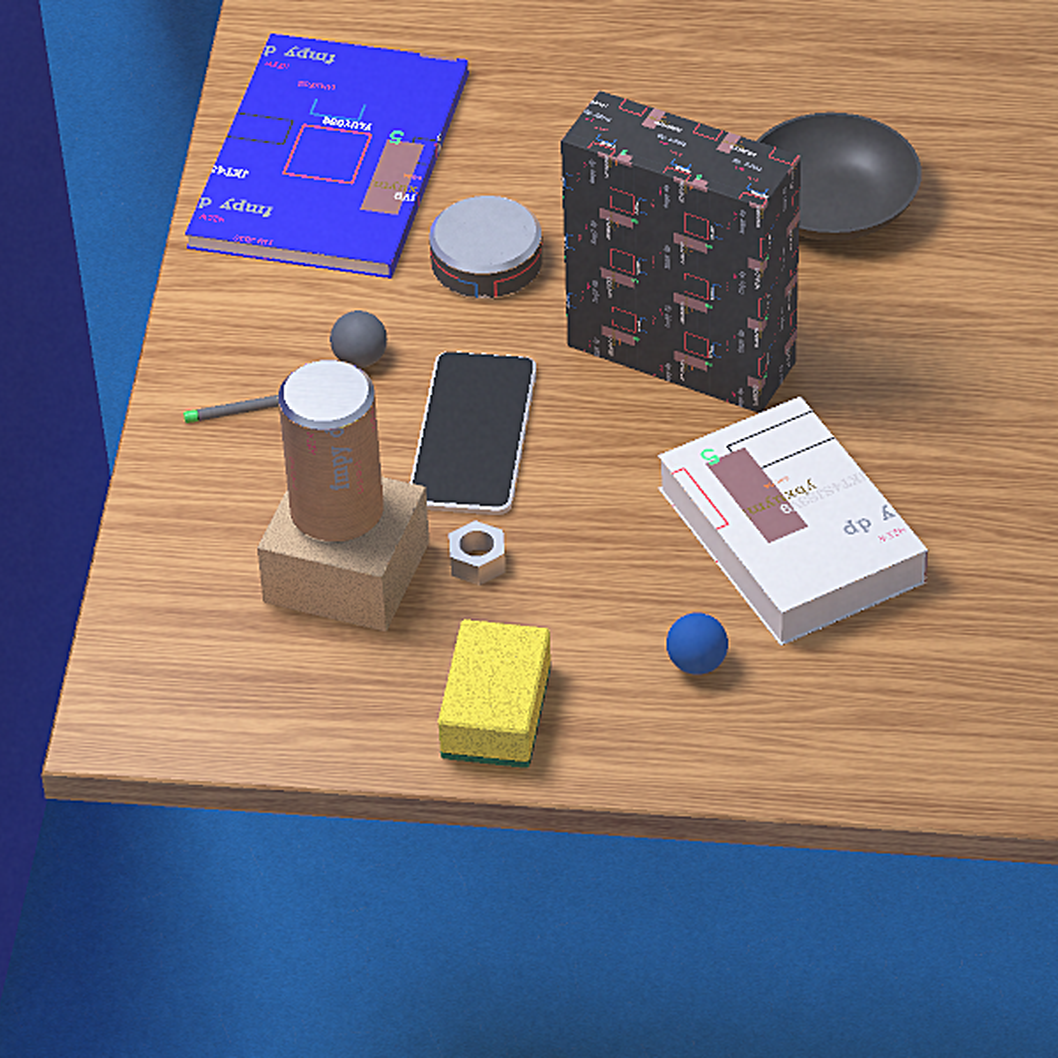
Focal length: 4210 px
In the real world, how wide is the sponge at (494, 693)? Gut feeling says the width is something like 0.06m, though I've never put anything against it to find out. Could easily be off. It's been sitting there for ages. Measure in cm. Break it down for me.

Distance from the camera ≈ 286.7 cm
Opposite edges: (446, 683), (542, 704)
Span in the image = √((542 - 446)² + (704 - 683)²) = 98 px
True span = distance from the camera · span in the image / focal length = 286.7 · 98 / 4210 = 6.7 cm
